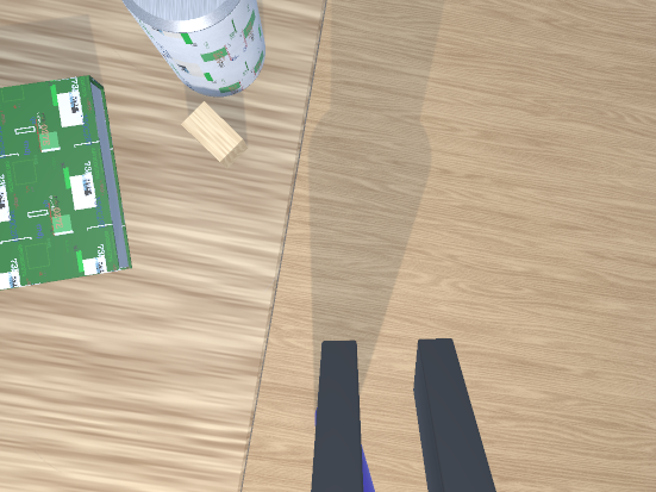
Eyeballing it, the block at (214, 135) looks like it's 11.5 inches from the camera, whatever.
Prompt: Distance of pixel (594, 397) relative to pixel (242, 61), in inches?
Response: 51.9

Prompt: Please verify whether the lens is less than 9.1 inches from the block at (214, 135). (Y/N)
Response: N.

